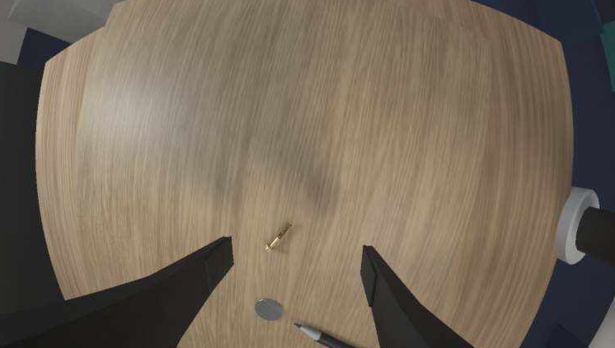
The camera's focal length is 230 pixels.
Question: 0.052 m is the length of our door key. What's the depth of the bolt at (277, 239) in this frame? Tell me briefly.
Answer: The z-distance from the camera to the bolt at (277, 239) is 0.16 m.

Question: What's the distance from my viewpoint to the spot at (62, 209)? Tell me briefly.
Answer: Relative to the camera, the spot at (62, 209) sits at a depth of 0.191 m.

